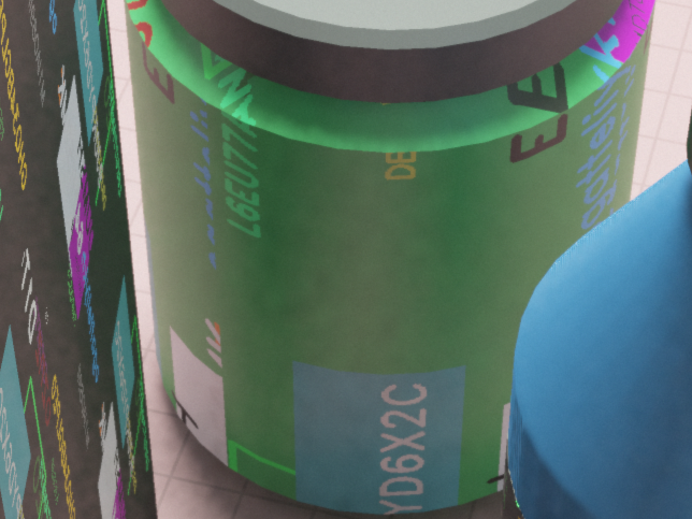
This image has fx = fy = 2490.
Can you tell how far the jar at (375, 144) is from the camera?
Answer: ~37.6 cm
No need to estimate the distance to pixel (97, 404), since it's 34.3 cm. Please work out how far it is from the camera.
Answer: 34.3 cm
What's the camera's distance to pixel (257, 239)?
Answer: ~38.4 cm
